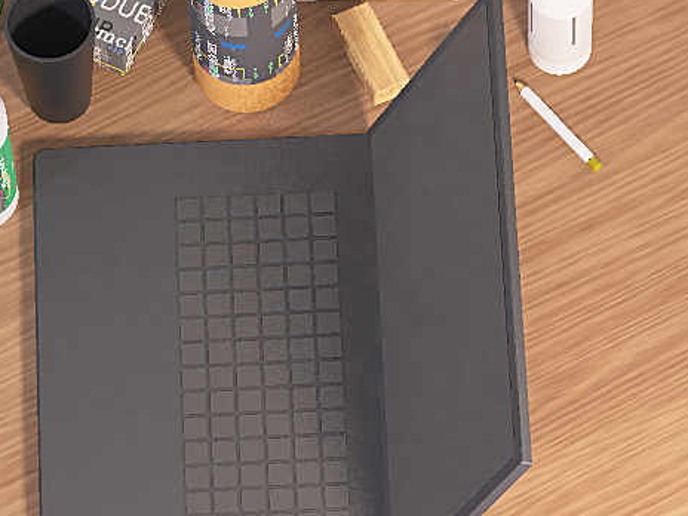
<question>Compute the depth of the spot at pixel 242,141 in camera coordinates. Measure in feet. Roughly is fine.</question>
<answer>13 ft.</answer>
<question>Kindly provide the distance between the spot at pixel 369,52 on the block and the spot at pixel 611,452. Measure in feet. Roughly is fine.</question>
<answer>1 ft.</answer>
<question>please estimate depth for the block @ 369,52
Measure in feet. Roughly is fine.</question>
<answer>13 ft.</answer>
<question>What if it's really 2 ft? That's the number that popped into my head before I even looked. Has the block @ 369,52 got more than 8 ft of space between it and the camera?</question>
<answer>Yes.</answer>
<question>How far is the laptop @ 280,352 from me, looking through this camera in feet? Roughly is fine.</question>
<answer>13 ft.</answer>
